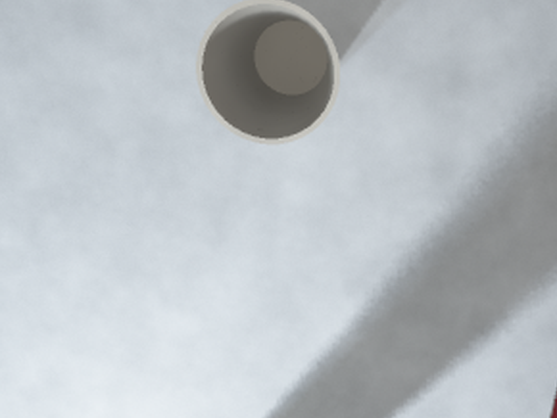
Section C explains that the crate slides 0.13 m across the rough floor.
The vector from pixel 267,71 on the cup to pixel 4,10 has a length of 0.16 m.
